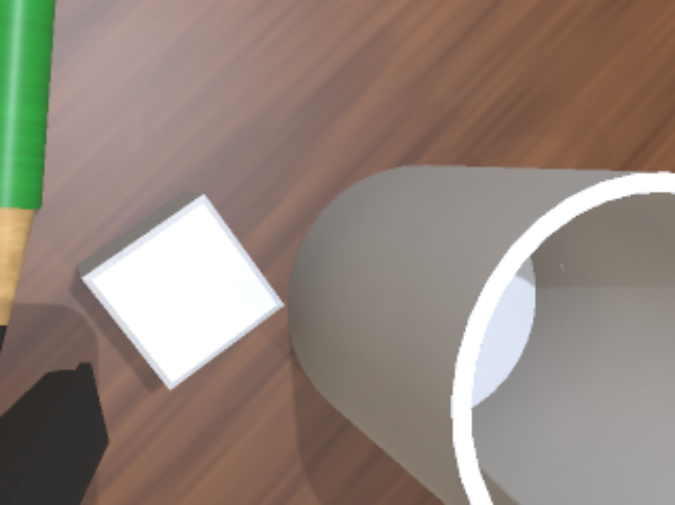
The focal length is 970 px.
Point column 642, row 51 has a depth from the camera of 25.6 cm.
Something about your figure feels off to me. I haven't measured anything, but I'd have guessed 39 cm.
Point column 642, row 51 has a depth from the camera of 25.6 cm.
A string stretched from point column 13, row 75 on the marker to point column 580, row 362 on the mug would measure 13.7 cm.
